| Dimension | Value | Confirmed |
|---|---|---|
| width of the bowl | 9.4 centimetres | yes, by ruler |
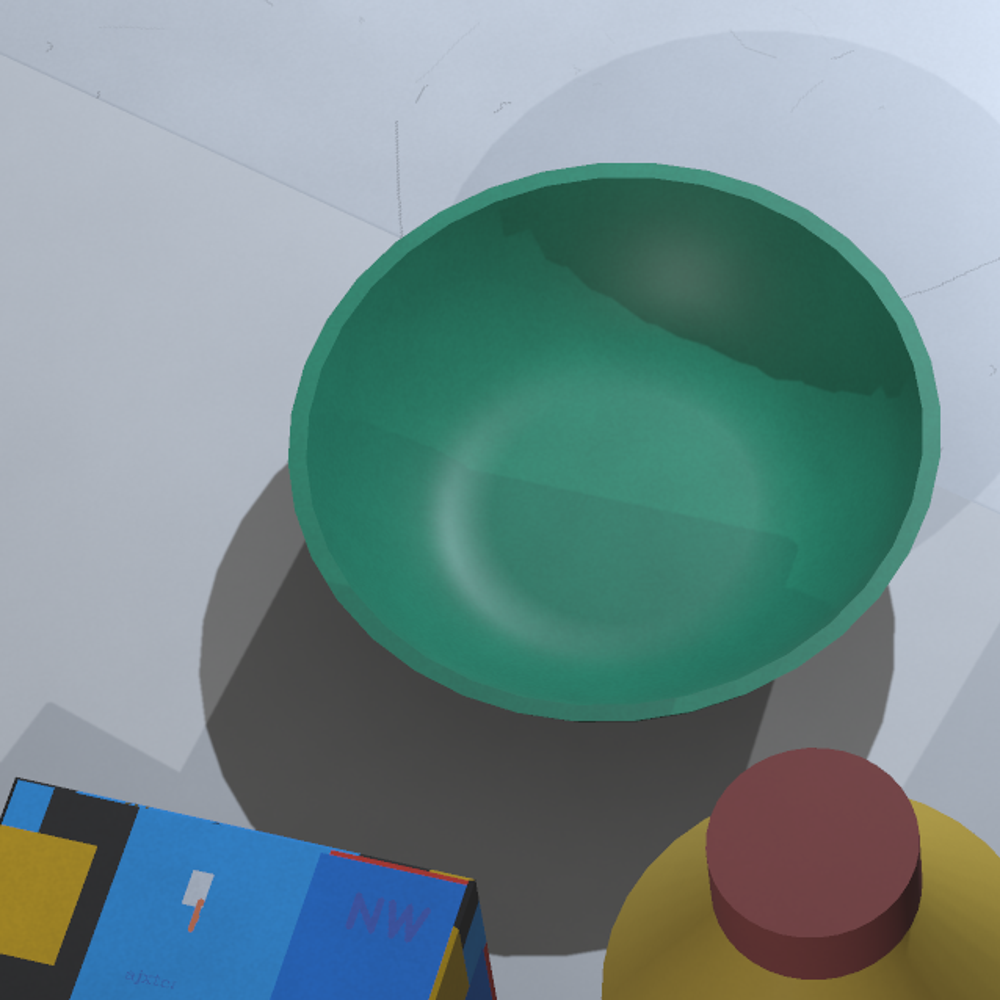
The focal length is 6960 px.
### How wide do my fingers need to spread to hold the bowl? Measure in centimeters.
9.4 cm

